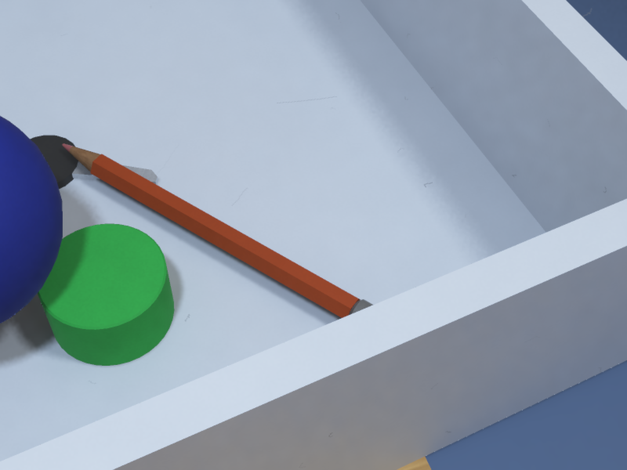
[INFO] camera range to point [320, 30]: 39.2 cm
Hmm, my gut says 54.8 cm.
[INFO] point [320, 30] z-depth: 39.2 cm
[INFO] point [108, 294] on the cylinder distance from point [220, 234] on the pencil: 4.5 cm
